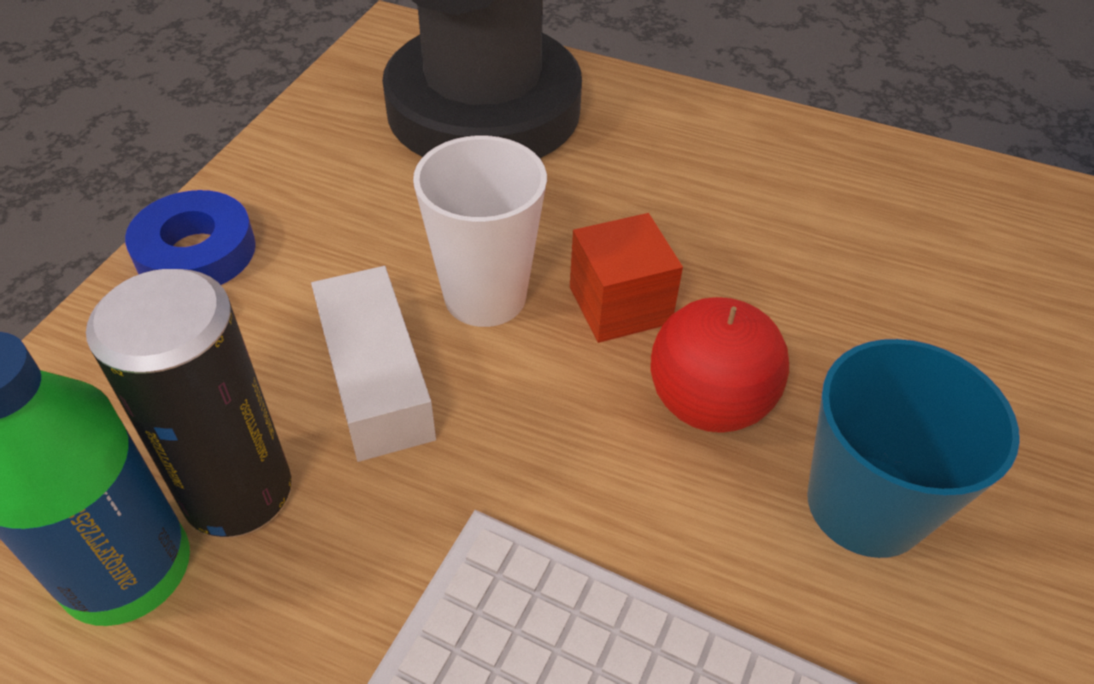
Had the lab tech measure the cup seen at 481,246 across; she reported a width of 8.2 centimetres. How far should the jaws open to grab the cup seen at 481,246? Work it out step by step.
Physical size = 8.2 cm (as stated)
There's nothing to calculate: the width is 8.2 cm.
